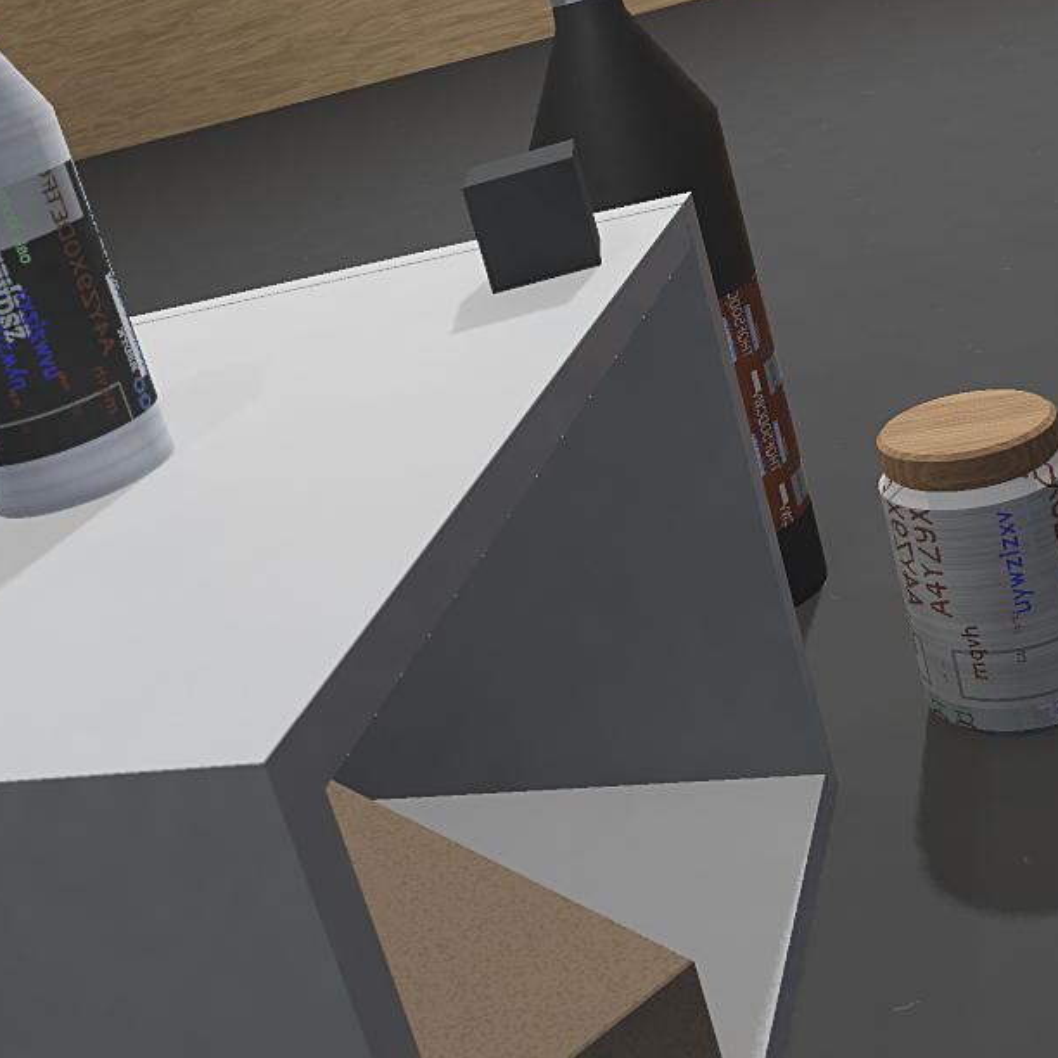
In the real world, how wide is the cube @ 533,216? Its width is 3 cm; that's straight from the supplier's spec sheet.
3 cm
